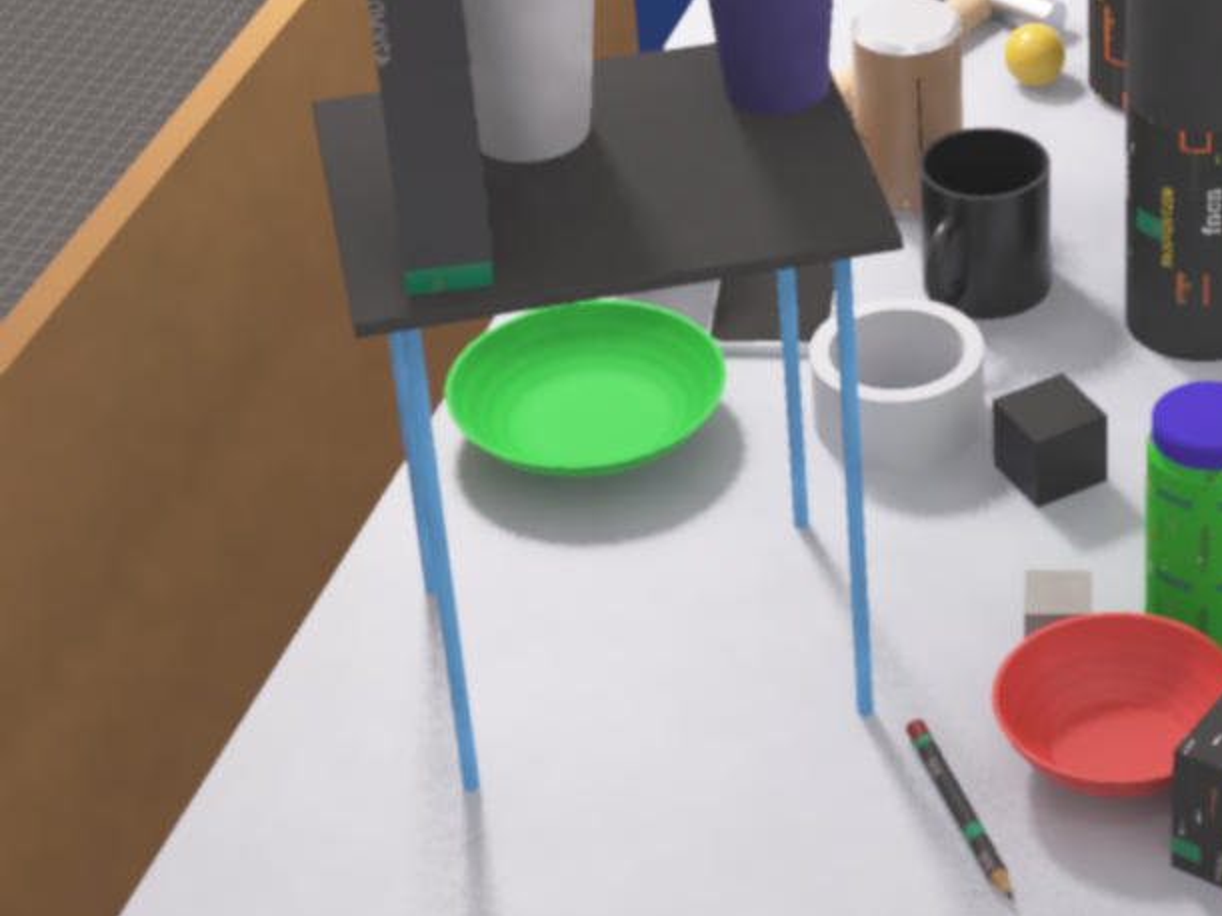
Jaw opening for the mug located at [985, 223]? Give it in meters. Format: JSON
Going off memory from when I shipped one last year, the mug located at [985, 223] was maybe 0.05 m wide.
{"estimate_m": 0.07}

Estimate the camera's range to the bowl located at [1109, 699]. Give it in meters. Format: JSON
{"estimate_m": 1.76}

